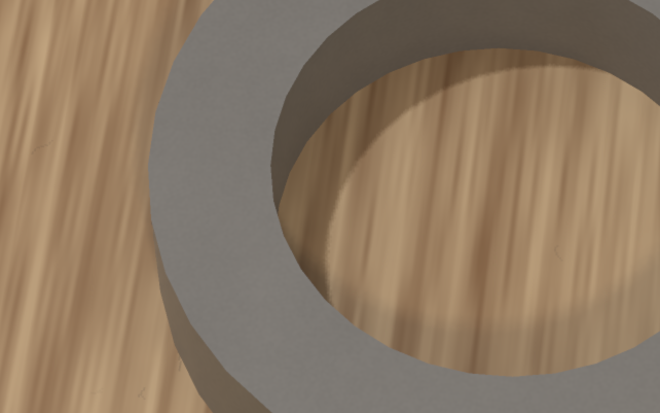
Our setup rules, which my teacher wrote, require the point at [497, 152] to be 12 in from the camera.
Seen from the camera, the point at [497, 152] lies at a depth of 21.1 in.
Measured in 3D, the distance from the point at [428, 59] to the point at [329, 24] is 1.2 in.
